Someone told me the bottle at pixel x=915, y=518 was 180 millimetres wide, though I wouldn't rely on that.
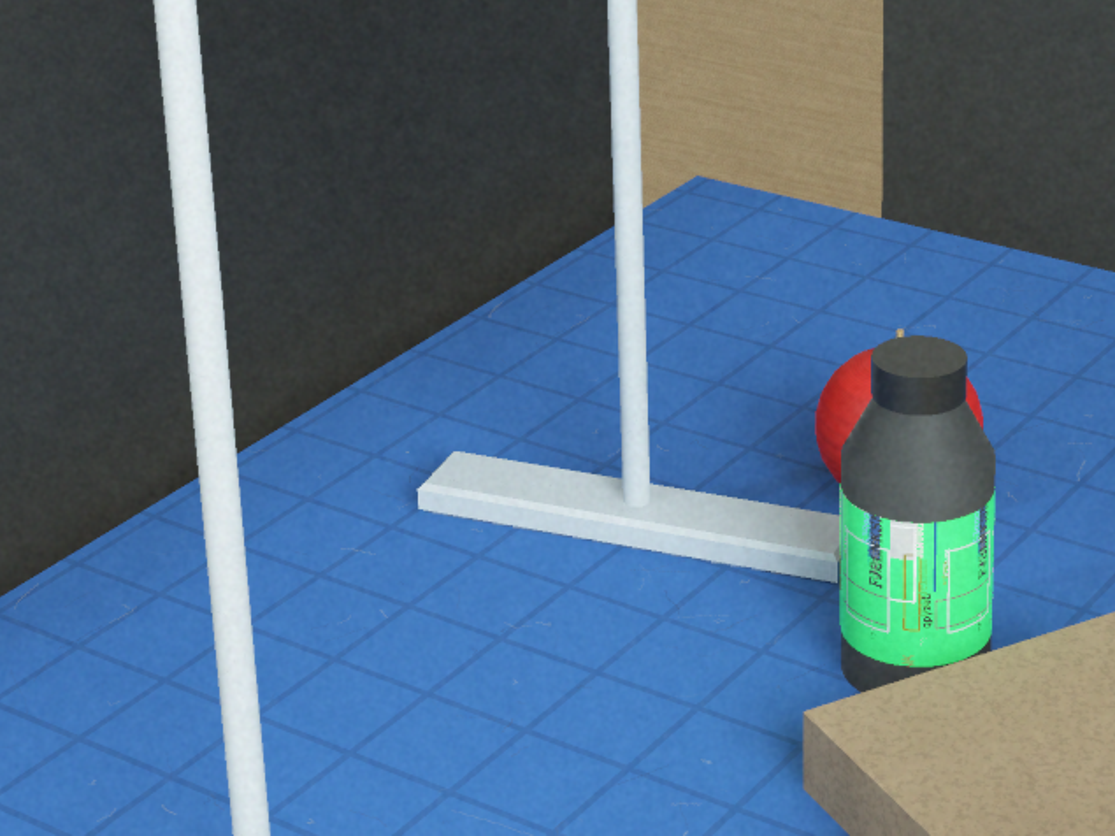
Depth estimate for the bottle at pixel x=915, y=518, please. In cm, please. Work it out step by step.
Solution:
Actual size ≈ 4.7 cm
Endpoints: (841, 513), (992, 513)
Size in the image = 992 - 841 = 151 px
Focal length ≈ 2780 px
Distance from the camera = focal length × actual size / size in the image = 2780 × 4.7 / 151 = 86.5 cm
